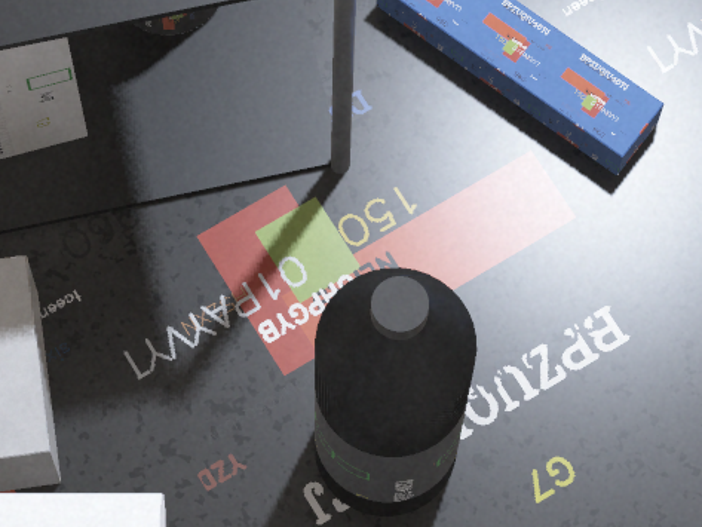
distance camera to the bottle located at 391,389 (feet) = 5
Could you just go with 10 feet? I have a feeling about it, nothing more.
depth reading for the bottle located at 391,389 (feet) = 5
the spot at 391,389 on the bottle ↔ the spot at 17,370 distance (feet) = 1
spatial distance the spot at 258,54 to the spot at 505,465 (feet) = 1
